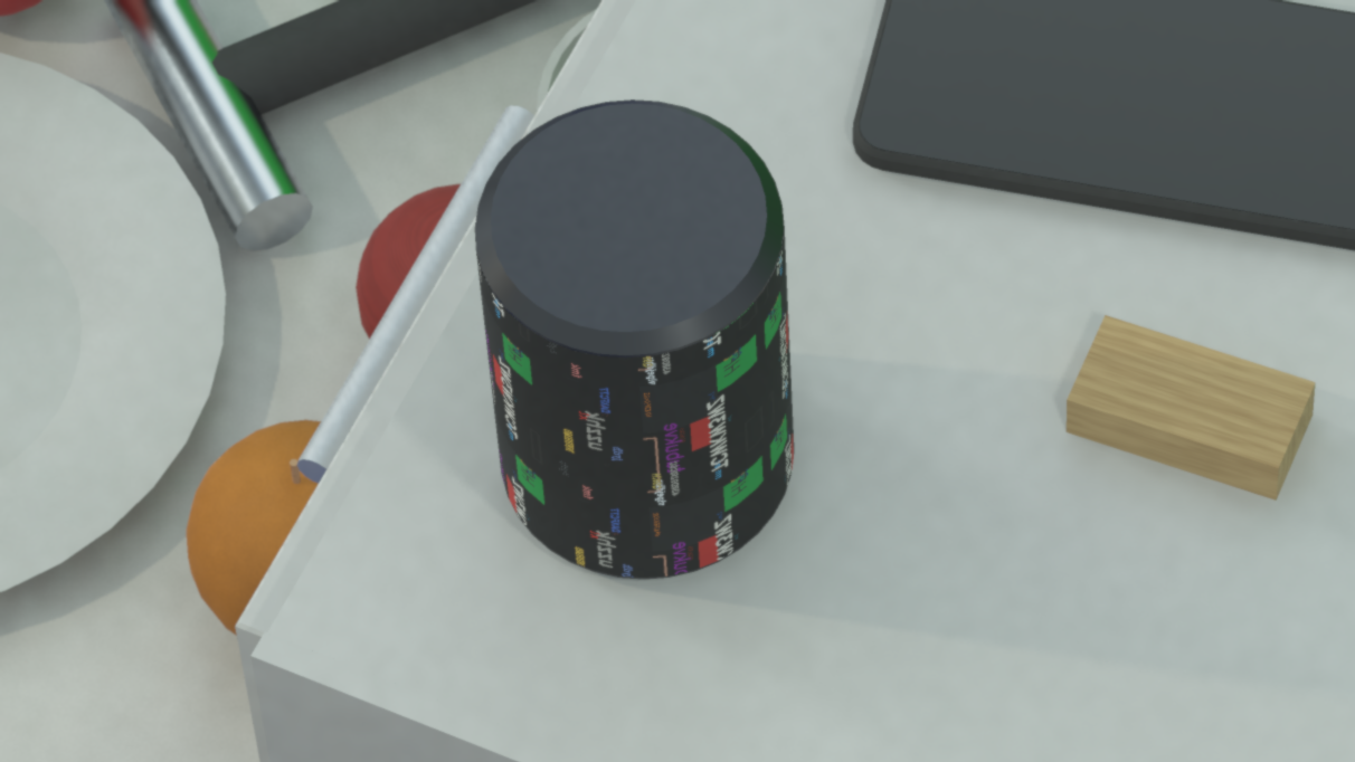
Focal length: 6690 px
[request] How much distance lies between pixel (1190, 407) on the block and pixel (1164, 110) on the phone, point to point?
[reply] 0.1 meters
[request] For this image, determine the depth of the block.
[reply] 1.68 meters
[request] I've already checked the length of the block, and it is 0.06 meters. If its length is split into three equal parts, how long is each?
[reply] 0.02 meters
